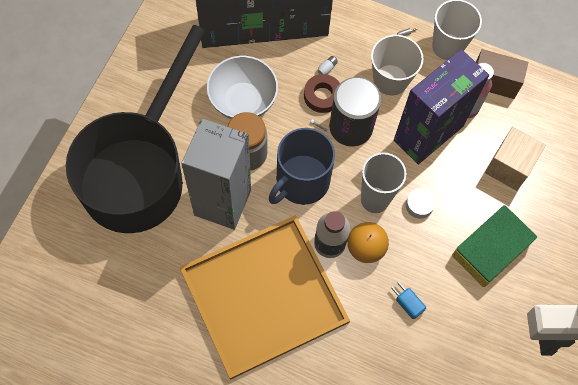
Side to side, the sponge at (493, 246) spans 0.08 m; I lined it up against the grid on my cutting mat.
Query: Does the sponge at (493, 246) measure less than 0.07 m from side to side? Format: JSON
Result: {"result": false}
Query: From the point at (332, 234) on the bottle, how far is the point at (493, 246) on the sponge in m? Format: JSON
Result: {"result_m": 0.29}
